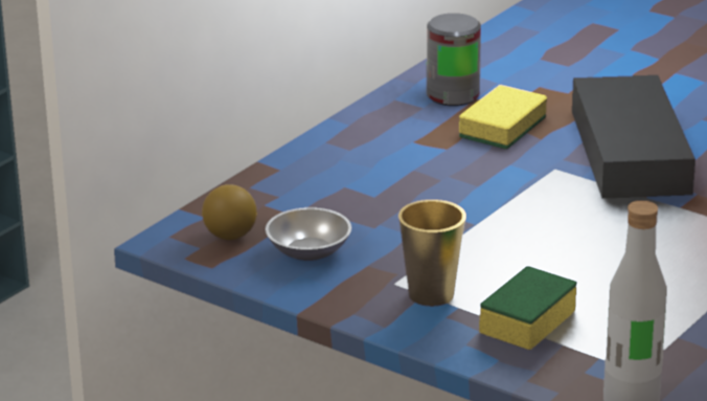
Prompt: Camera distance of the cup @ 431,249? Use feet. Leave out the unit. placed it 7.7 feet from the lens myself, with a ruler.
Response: 7.7

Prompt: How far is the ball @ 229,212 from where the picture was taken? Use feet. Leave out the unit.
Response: 8.2

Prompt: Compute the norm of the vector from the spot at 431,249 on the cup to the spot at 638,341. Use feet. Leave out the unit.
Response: 1

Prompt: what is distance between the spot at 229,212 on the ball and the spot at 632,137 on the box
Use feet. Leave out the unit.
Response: 1.7

